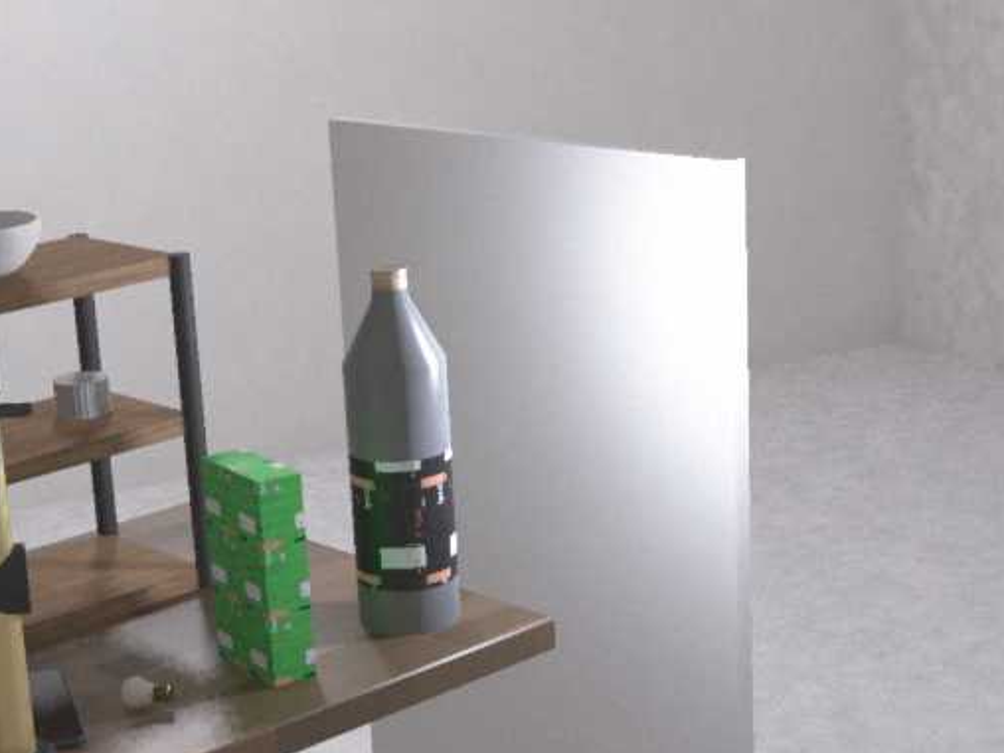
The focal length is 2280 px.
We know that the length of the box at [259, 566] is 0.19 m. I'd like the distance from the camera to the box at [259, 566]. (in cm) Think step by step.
Physical span = 19.0 cm (from the question)
Opposite edges: (250, 452), (269, 682)
Span in the image = sqrt((269 - 250)^2 + (682 - 452)^2) = 231 px
Distance from the camera = focal length * physical span / span in the image = 2280 * 19.0 / 231 = 187.5 cm
